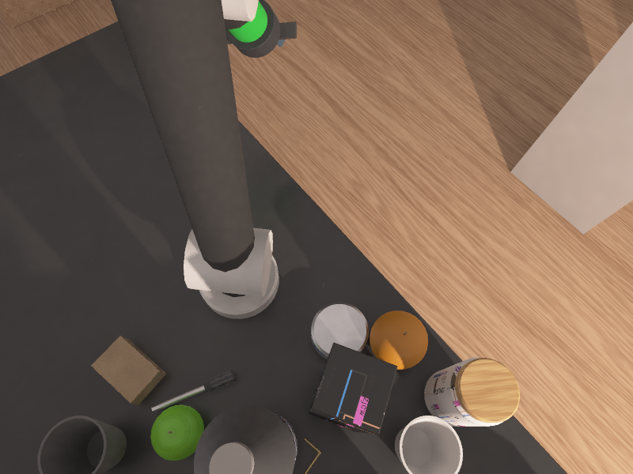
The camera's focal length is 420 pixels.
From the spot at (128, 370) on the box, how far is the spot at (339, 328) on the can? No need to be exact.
0.3 m
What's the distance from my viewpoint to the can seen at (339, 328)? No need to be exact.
0.62 m
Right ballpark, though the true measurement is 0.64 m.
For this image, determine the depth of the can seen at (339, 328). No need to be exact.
0.64 m
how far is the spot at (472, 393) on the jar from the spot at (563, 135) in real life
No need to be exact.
1.11 m
